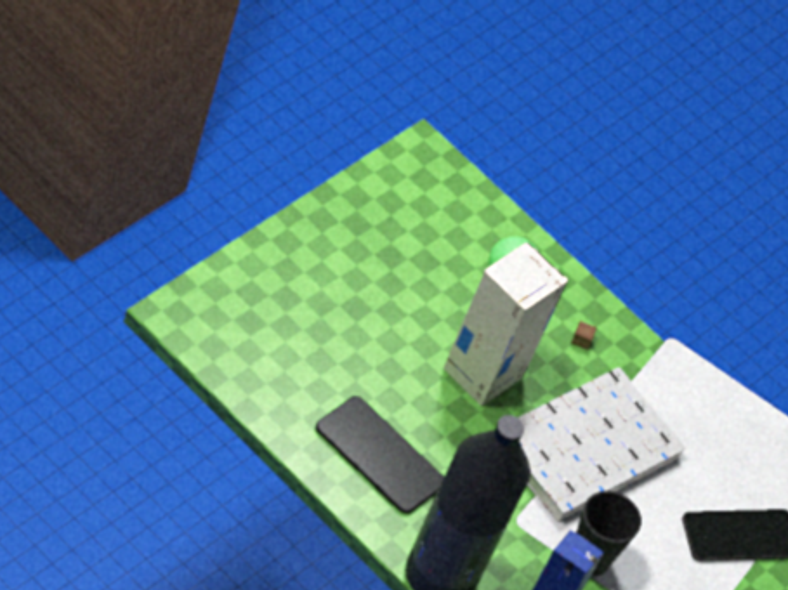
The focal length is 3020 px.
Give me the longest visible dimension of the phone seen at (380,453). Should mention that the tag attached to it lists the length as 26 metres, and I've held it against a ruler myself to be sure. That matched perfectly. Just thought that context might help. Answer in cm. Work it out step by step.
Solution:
26 metres can't be right, so I'll go by the picture.
Depth ≈ 359.5 cm
Edge pixels: (335, 410), (426, 498)
Apparent size = sqrt((426 - 335)^2 + (498 - 410)^2) = 127 px
Actual size = depth * apparent size / focal length = 359.5 * 127 / 3020 = 15.1 cm
